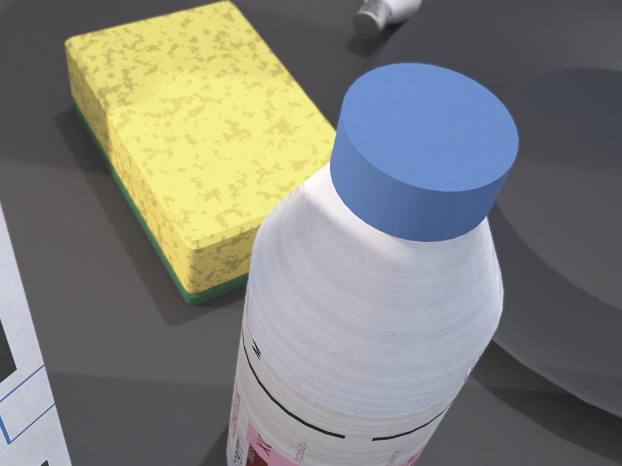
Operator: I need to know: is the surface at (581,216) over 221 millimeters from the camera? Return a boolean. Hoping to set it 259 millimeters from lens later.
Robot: True
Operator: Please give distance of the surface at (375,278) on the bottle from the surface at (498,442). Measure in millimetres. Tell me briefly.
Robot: Straight line: 135 millimeters.
